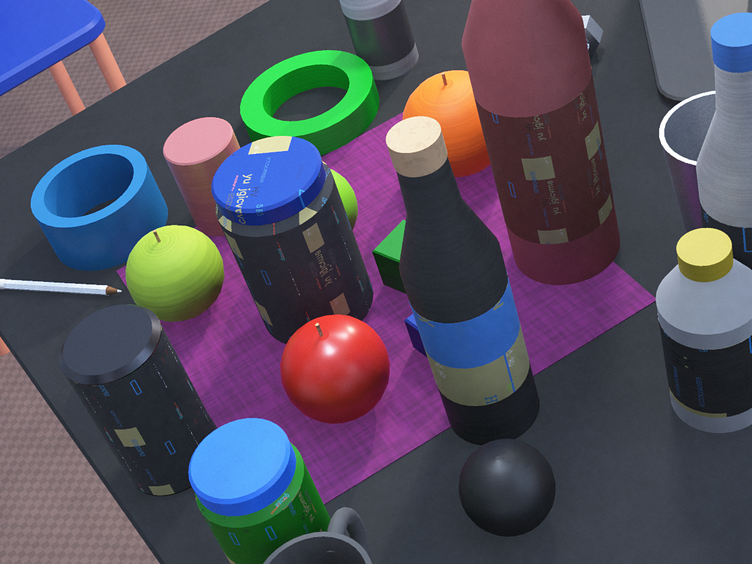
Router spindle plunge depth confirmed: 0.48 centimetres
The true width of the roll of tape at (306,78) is 11.3 centimetres.
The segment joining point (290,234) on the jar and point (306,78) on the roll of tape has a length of 32.9 centimetres.
